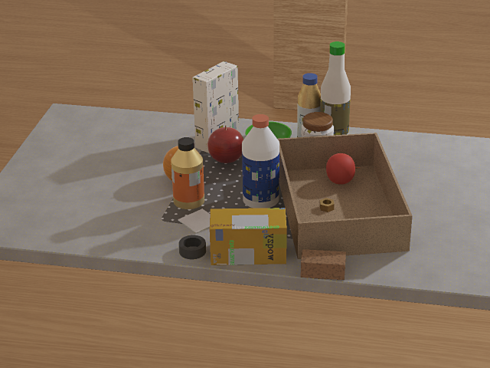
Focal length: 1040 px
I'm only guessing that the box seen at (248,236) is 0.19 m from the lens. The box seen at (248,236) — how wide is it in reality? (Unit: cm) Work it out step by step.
Depth ≈ 177.0 cm
Endpoints: (210, 237), (285, 235)
Size in pixels = √((285 − 210)² + (237 − 235)²) = 75 px
True size = depth × size in pixels / focal length = 177.0 × 75 / 1040 = 12.8 cm
